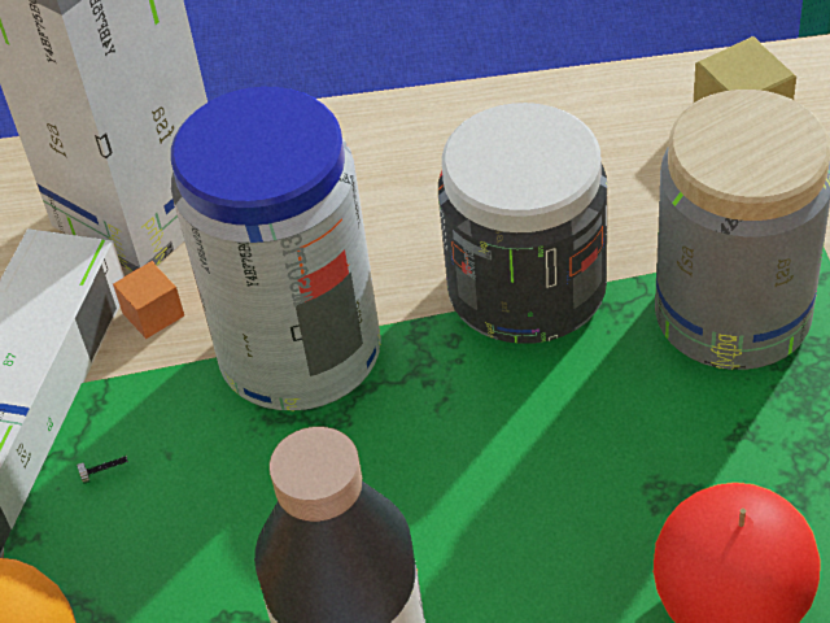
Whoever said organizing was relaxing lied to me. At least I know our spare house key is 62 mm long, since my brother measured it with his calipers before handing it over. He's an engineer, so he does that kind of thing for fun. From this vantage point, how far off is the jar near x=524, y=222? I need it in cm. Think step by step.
Real span ≈ 11.7 cm
Opposite edges: (522, 103), (522, 343)
Span in pixels = 343 − 103 = 240 px
Focal length ≈ 1690 px
Depth = focal length × real span ÷ span in pixels = 1690 × 11.7 ÷ 240 = 82.4 cm
